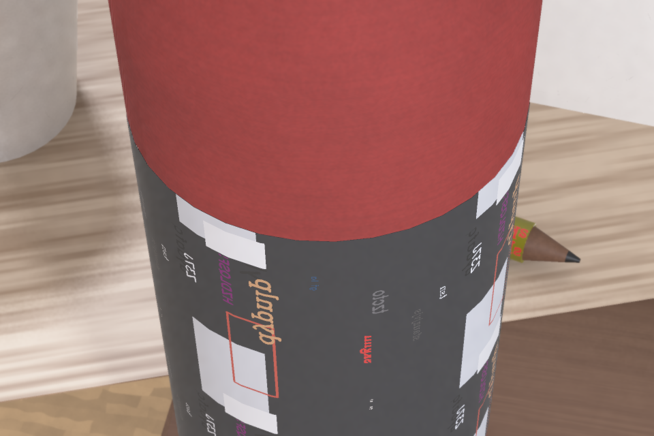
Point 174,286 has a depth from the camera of 297 millimeters.
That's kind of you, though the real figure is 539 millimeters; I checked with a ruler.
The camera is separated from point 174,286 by 539 millimeters.
